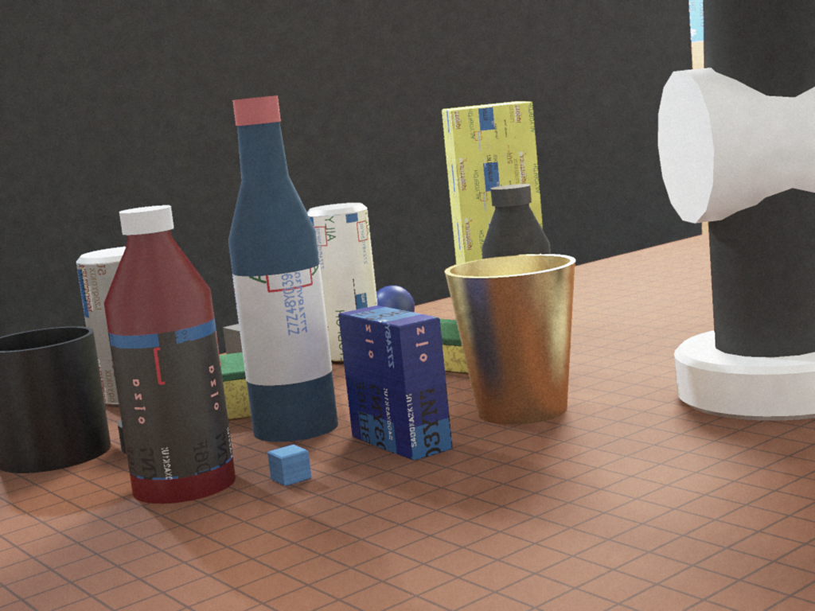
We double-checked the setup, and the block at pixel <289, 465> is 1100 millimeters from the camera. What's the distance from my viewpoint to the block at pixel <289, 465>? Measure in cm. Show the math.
Distance from the camera = 110.0 cm (given)
There's nothing to calculate: the depth is 110.0 cm.
